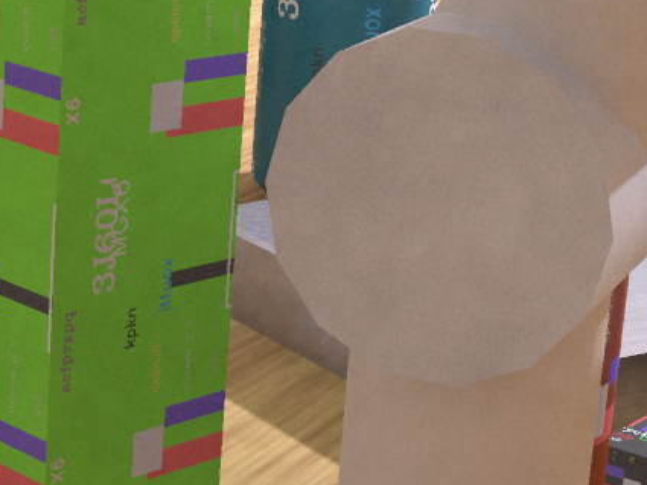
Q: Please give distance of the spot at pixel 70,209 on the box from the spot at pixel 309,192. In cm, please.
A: 14.1 centimetres.
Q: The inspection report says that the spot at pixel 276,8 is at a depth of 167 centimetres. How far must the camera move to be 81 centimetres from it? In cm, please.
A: 86 centimetres.
